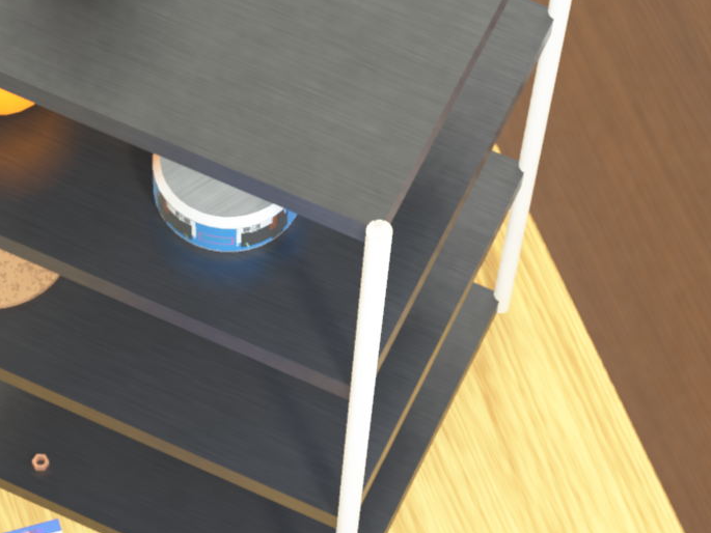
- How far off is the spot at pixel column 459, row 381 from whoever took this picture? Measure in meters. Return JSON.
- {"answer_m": 1.9}
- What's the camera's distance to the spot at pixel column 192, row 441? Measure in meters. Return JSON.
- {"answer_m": 1.6}
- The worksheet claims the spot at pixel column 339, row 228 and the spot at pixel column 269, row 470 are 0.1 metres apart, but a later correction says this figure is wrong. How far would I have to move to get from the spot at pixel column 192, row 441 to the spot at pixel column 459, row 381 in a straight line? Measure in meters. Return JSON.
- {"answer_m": 0.3}
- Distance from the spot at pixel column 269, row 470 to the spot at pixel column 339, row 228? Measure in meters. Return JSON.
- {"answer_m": 0.3}
